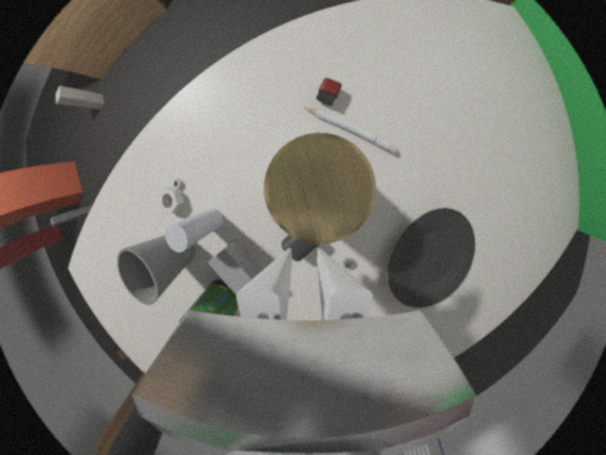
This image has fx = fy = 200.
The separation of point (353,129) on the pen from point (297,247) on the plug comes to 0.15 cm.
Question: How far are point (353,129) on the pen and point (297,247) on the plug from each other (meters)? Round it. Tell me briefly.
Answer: That 0.15 cm doesn't fit this picture. I'd estimate 0.15 meters.

